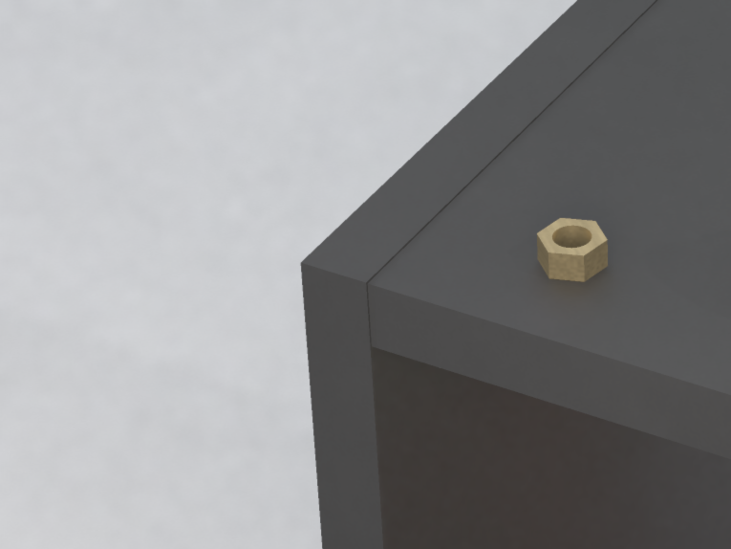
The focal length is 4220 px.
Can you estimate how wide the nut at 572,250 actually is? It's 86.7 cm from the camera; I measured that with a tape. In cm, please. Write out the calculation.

Distance ≈ 86.7 cm (from the question)
Endpoints: (537, 250), (607, 250)
Apparent size = 607 - 537 = 70 px
Actual size = distance × apparent size / focal length = 86.7 × 70 / 4220 = 1.4 cm
